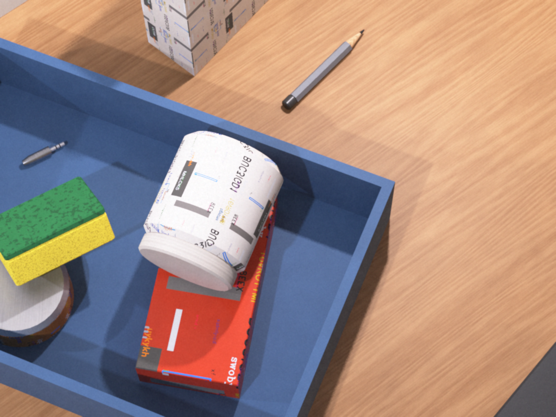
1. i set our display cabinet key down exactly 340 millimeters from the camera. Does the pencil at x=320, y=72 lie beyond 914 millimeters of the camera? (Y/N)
Y
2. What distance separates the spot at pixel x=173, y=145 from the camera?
1287 millimeters
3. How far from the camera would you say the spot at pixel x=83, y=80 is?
1240 millimeters
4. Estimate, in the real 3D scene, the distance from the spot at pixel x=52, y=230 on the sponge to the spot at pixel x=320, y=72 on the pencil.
298 millimeters
